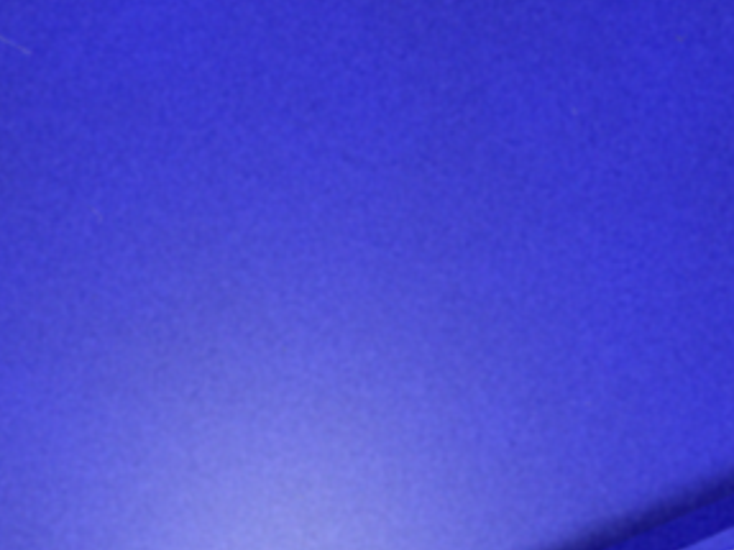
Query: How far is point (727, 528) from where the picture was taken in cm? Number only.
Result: 22.4
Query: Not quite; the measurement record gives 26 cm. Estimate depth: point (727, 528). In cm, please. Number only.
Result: 26
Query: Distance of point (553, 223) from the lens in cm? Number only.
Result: 25.1
